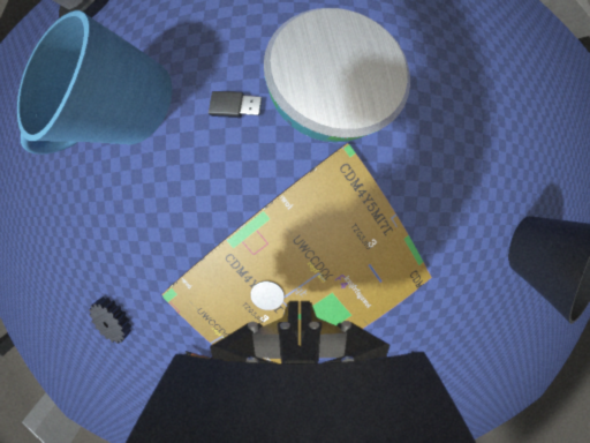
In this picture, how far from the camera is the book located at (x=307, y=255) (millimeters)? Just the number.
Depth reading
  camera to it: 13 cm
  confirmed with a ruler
130
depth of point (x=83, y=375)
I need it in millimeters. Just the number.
184
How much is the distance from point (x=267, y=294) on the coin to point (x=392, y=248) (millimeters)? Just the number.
78
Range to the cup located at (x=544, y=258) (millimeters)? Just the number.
102
